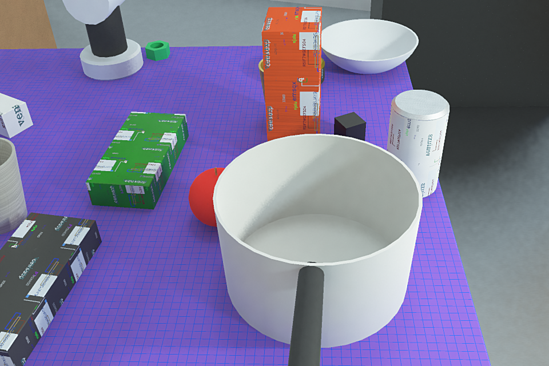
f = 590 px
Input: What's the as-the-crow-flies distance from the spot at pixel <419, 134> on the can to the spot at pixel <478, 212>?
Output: 1.416 m
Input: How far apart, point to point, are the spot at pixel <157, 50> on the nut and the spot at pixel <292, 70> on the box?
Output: 0.427 m
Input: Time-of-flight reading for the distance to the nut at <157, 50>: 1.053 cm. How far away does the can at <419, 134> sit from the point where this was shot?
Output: 0.667 m
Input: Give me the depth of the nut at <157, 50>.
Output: Roughly 1.053 m. The 1.053 cm figure must have the wrong number or unit.
